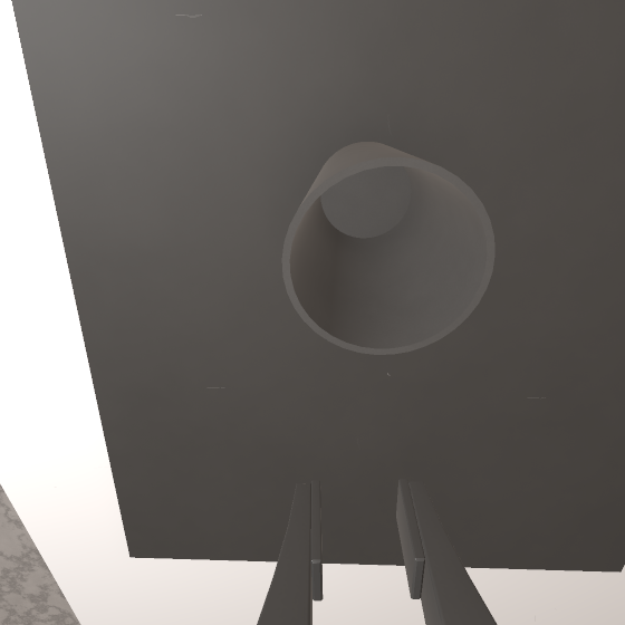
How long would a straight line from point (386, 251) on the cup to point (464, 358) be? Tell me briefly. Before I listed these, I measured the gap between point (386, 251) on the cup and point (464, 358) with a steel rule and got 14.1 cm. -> 14.1 cm
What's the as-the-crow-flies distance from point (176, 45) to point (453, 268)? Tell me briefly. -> Straight line: 22.9 cm.
